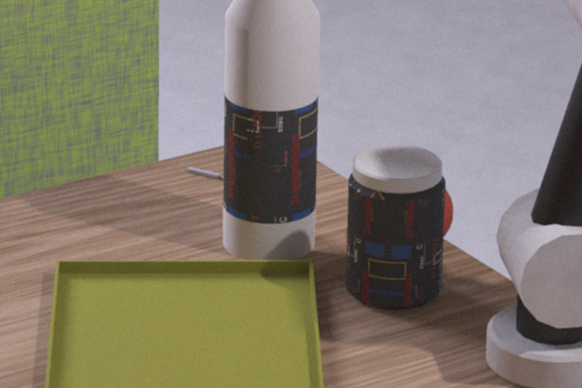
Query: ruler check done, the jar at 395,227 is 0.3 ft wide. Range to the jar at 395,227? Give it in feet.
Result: 9.6 ft
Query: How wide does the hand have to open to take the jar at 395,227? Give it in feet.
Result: 0.3 ft
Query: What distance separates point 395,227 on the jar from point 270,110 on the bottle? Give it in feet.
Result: 0.6 ft
